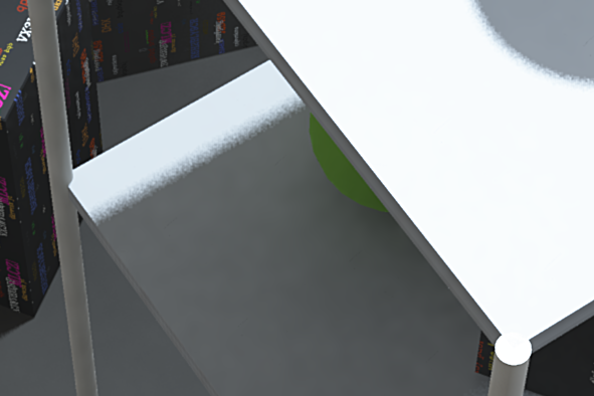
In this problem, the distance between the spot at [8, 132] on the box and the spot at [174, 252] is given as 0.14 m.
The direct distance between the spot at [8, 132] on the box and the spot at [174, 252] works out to 0.14 m.
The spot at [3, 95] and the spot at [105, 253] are 0.14 m apart.
